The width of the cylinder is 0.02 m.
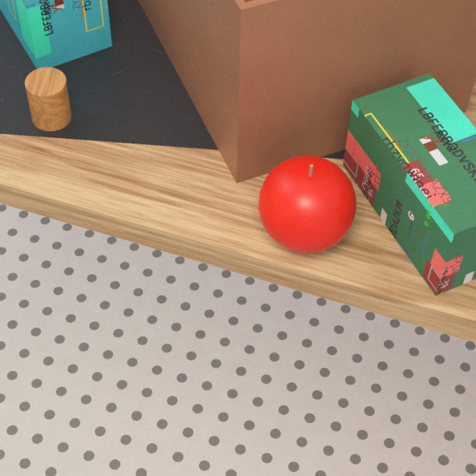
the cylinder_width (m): 0.02
